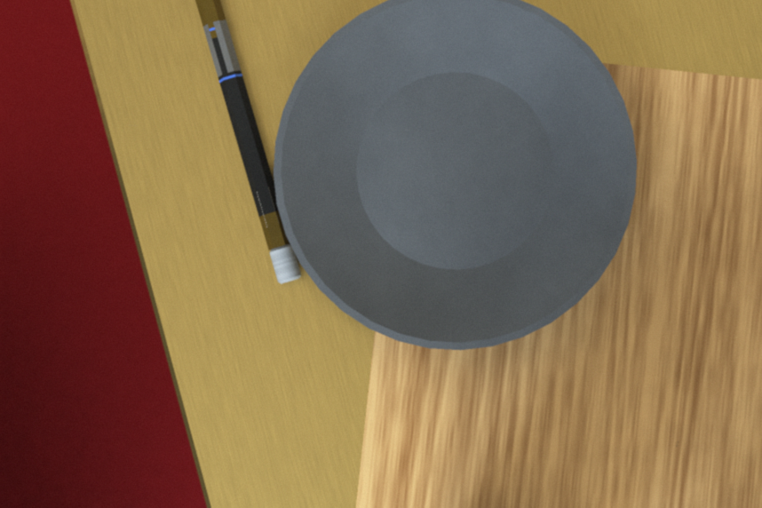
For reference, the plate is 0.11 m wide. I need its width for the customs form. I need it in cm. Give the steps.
Real size = 11.0 cm (as stated)
No estimate is needed, so the answer is 11.0 cm.
